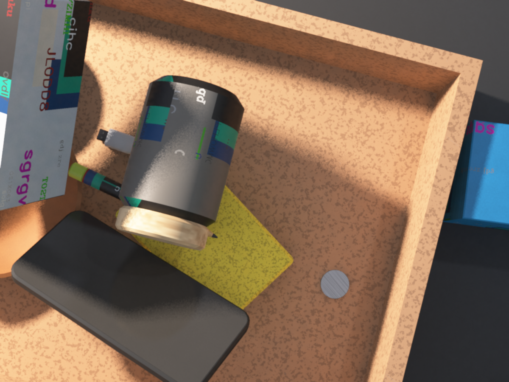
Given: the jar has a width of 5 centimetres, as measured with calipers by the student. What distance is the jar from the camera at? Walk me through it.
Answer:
True size ≈ 5.0 cm (from the question)
Endpoints: (131, 148), (228, 173)
Size in the image = √((228 - 131)² + (173 - 148)²) = 100 px
Focal length ≈ 860 px
Distance = focal length · true size / size in the image = 860 · 5.0 / 100 = 43.0 cm
